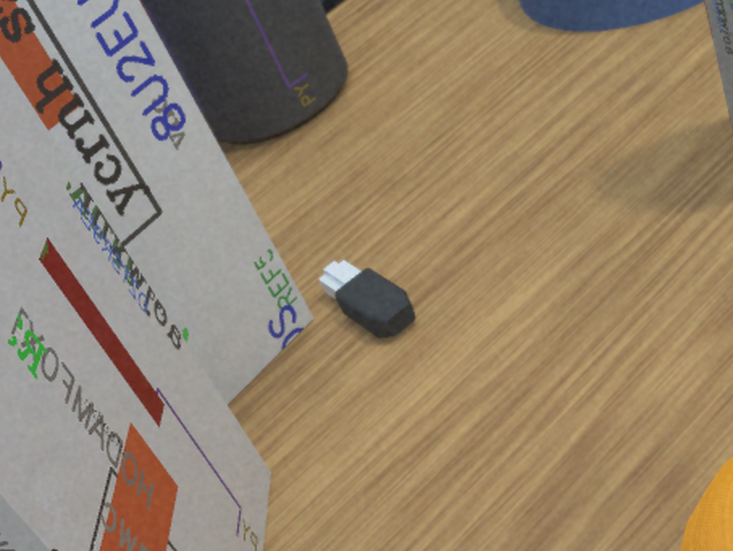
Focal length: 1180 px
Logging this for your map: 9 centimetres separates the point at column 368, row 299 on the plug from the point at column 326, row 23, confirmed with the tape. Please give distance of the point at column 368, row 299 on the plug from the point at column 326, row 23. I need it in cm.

9 cm.

